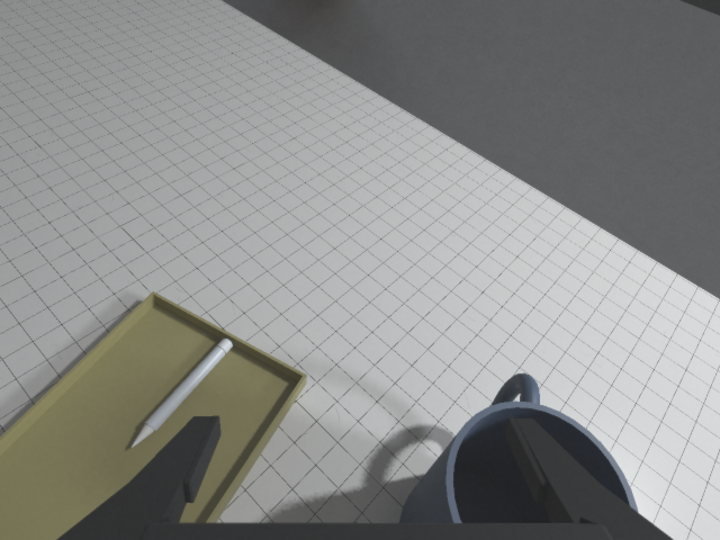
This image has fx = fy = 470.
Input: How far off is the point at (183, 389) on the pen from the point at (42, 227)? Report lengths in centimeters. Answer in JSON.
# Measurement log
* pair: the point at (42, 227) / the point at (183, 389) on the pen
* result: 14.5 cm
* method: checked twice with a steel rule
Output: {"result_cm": 14.5}
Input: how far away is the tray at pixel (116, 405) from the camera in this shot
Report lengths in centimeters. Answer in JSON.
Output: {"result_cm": 21.4}
